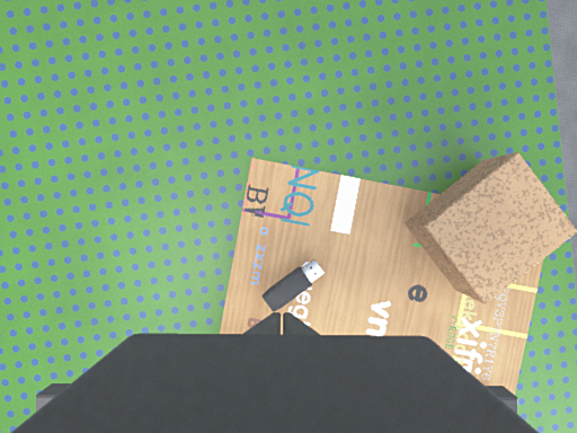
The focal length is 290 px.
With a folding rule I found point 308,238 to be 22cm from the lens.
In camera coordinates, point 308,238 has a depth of 22cm.
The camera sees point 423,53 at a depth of 21.9cm.
